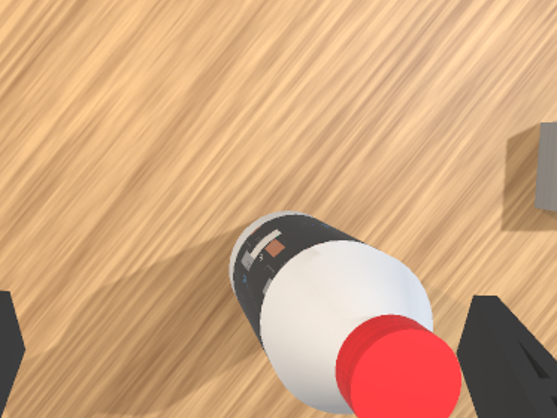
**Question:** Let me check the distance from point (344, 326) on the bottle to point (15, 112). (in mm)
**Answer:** 177

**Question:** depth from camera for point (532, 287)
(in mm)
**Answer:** 321

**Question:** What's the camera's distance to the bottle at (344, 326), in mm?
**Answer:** 171

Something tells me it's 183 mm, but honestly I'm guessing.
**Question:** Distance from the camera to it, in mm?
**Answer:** 171

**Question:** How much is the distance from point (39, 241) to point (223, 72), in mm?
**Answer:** 114

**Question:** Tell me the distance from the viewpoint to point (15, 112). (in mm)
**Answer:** 258

